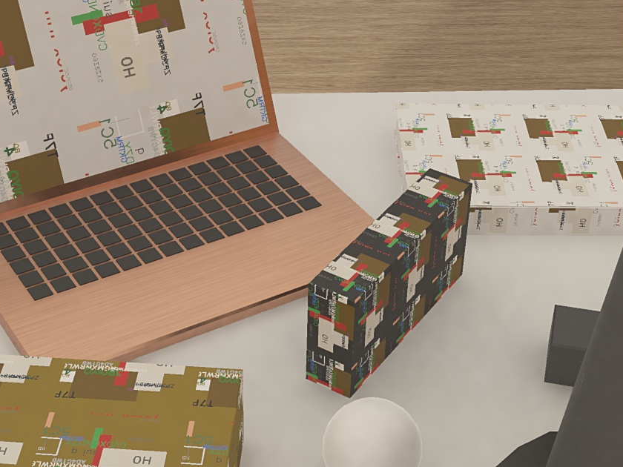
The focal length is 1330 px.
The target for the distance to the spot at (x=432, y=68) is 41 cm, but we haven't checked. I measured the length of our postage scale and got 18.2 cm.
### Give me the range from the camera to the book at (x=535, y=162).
Around 118 cm

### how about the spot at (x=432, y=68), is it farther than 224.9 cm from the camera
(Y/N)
Y

